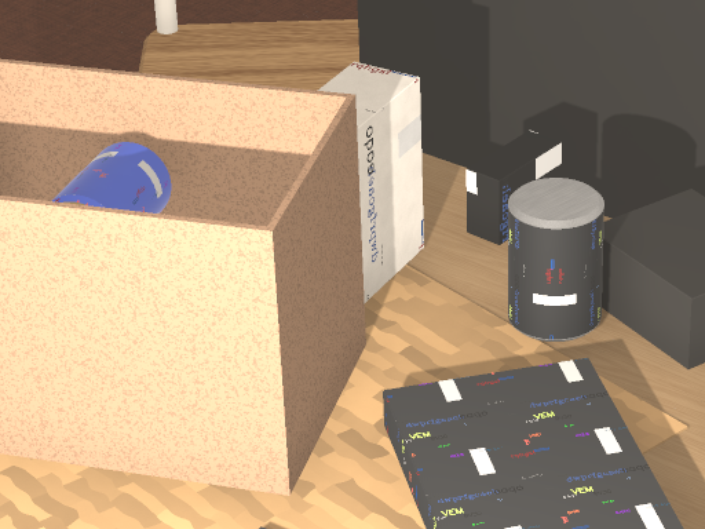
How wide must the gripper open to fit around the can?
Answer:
0.07 meters
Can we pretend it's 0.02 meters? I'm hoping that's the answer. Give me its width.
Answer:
0.07 meters
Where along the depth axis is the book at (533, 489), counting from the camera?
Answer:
1.58 meters
